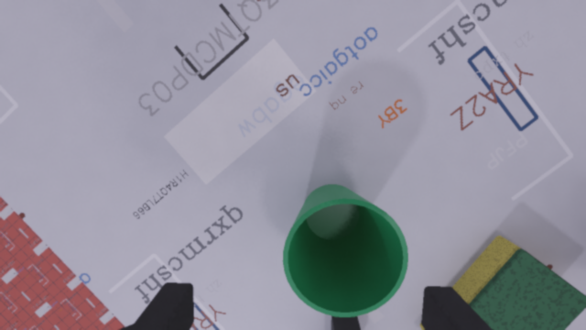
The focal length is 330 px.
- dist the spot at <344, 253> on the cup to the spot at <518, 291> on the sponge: 13.4 centimeters
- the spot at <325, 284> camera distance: 21.8 centimeters
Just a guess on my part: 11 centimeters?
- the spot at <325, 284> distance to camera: 21.8 centimeters
